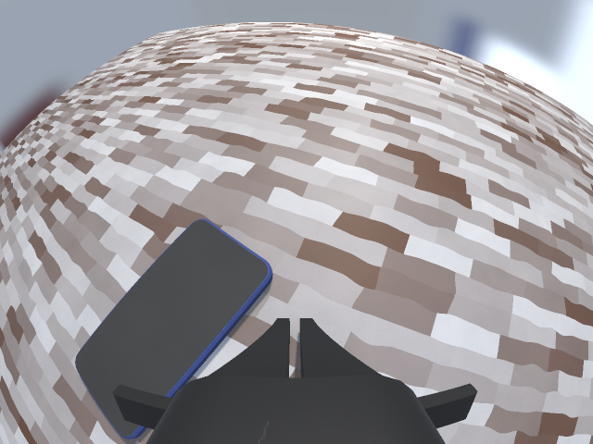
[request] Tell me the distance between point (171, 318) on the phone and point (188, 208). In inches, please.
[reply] 3.4 inches
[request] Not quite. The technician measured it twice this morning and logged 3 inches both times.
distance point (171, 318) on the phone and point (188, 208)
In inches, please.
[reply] 3 inches
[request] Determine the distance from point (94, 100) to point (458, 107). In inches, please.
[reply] 21.3 inches
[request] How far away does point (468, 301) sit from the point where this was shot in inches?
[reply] 4.6 inches
